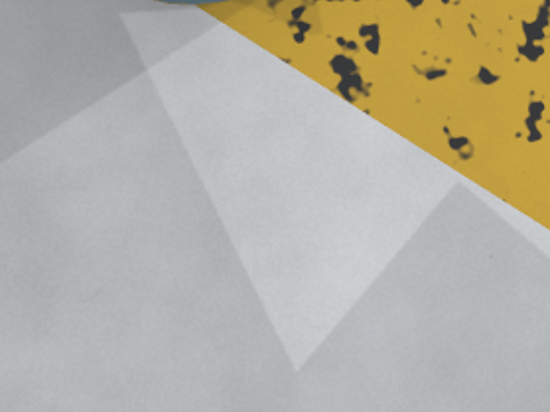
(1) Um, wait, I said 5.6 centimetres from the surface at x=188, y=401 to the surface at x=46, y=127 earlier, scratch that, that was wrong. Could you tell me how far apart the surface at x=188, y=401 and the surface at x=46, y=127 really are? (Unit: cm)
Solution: 7.3 cm
